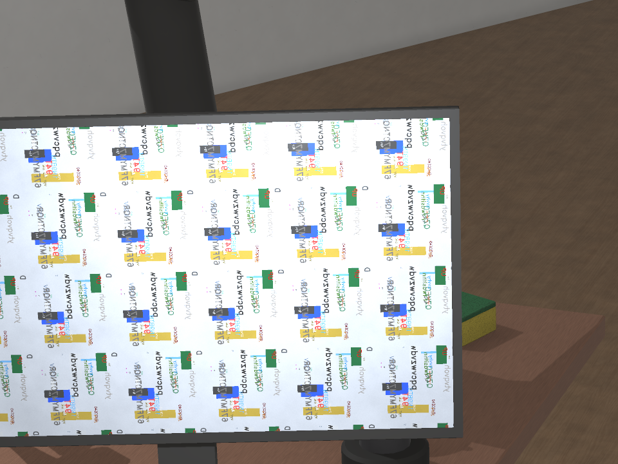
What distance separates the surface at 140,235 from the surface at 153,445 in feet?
1.5
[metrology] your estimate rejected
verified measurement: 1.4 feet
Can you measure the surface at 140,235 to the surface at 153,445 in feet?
1.4
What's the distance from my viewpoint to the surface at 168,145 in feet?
6.4
